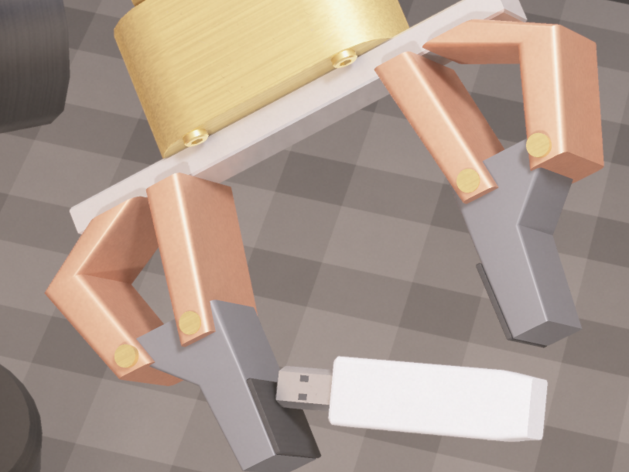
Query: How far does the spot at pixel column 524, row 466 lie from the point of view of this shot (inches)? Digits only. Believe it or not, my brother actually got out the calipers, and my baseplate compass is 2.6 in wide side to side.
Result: 41.8
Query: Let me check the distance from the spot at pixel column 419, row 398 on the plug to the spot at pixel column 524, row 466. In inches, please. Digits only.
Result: 17.8
